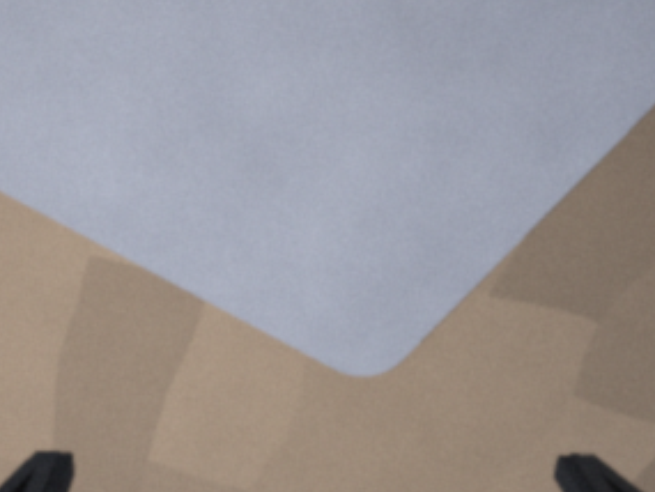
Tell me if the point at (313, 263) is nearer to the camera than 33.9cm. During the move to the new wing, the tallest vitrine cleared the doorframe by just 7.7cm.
Yes
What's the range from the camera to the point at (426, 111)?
19.5cm
